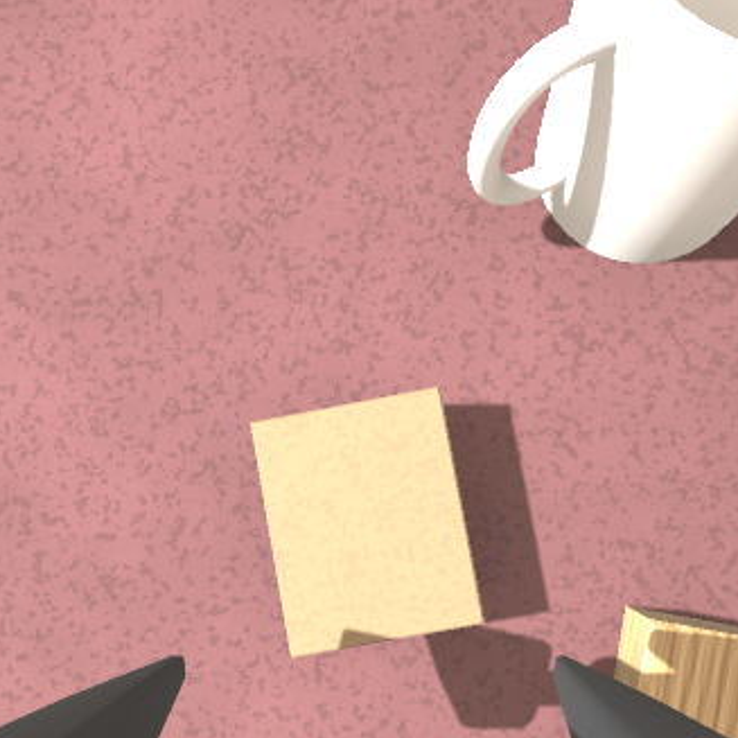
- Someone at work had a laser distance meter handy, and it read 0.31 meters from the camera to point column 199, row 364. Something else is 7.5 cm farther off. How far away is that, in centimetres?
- 38.5 cm
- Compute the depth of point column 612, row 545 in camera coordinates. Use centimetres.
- 27 cm
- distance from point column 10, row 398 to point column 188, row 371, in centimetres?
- 8.6 cm
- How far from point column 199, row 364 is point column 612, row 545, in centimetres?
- 20.7 cm
